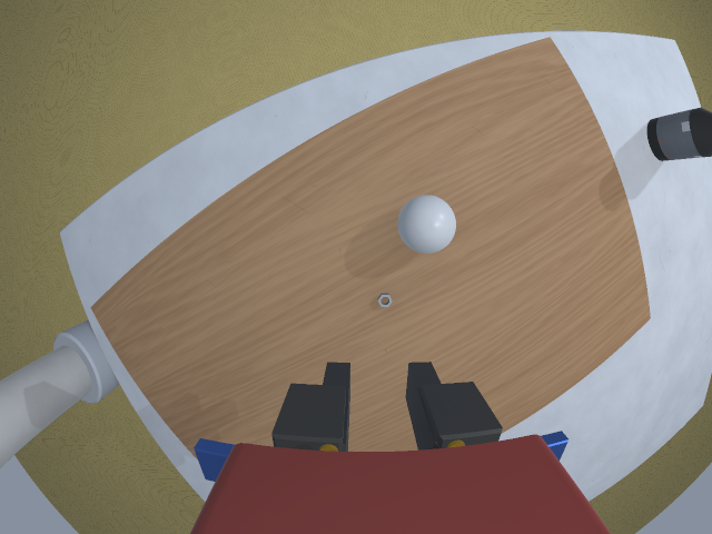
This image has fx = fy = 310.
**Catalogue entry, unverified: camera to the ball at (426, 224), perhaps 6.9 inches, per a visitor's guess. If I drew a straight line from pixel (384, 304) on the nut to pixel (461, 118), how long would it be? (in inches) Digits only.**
6.1

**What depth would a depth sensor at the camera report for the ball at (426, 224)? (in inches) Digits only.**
7.3

